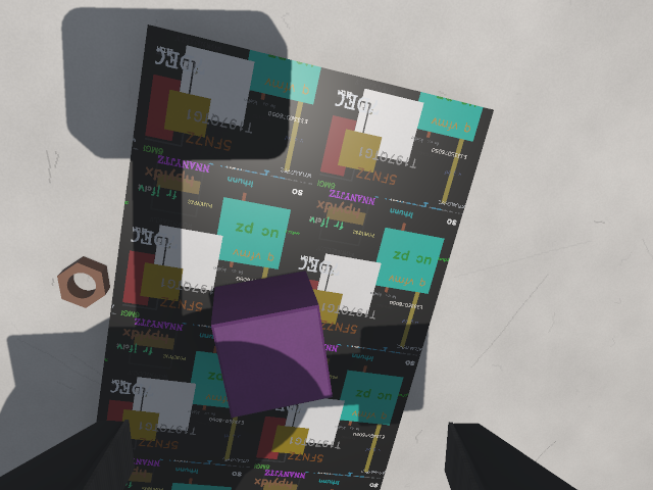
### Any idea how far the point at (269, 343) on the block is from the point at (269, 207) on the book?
5.2 cm

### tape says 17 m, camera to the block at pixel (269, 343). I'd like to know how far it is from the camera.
That 17 m doesn't fit this picture. I'd estimate 17.1 cm.

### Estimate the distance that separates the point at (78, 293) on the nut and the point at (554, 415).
22.9 cm

